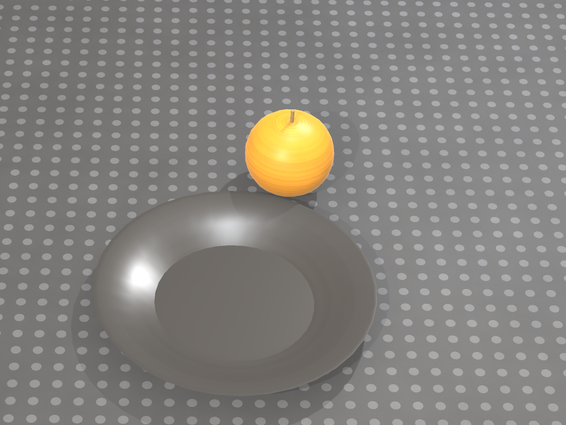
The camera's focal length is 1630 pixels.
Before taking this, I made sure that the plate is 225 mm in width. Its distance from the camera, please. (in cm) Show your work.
Physical span = 22.5 cm (as stated)
Opposite edges: (93, 293), (376, 293)
Span in the image = 376 - 93 = 283 px
Distance from the camera = focal length * physical span / span in the image = 1630 * 22.5 / 283 = 129.6 cm
